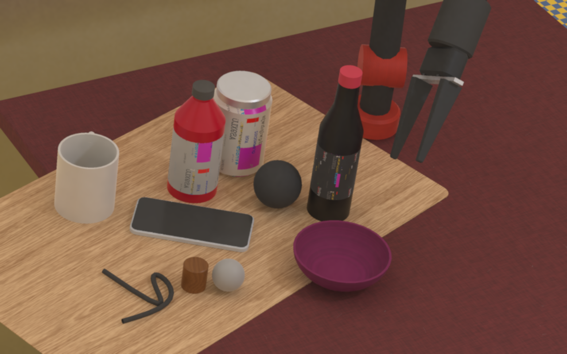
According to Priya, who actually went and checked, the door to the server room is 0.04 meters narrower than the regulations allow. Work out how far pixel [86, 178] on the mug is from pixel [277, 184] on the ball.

0.26 meters

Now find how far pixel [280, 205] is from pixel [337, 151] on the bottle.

0.12 meters

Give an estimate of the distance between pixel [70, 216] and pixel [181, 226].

0.15 meters

